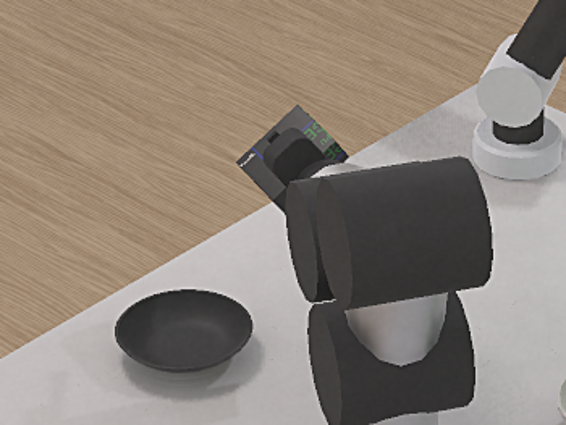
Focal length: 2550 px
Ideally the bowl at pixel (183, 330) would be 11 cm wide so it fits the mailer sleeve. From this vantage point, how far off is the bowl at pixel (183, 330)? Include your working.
True size ≈ 12.9 cm
Edges: (115, 331), (251, 331)
Size in pixels = 251 - 115 = 136 px
Depth = focal length * true size / size in pixels = 2550 * 12.9 / 136 = 241.9 cm
